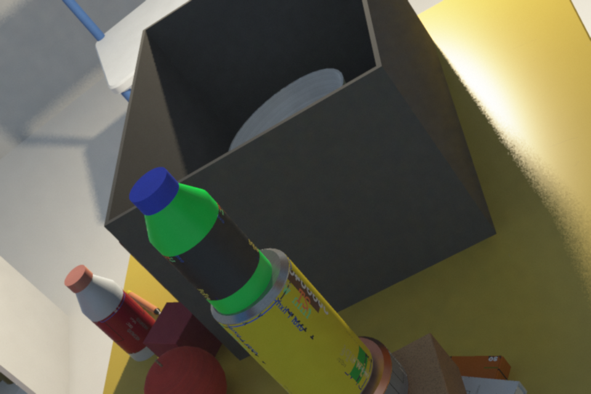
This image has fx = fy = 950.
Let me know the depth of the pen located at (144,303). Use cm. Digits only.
117.3
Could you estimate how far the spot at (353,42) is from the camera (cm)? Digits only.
122.6
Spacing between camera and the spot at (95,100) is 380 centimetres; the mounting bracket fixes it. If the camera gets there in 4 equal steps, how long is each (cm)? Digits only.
95
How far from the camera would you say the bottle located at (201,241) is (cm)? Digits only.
60.5
